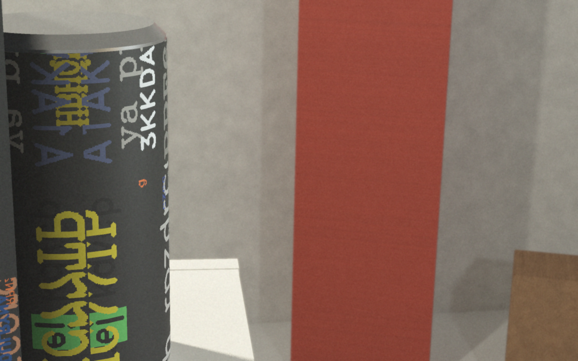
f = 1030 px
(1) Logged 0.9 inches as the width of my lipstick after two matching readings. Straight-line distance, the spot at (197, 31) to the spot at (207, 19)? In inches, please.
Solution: 2 inches
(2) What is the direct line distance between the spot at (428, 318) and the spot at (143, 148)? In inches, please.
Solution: 111.1 inches
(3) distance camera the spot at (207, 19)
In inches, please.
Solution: 127.8 inches
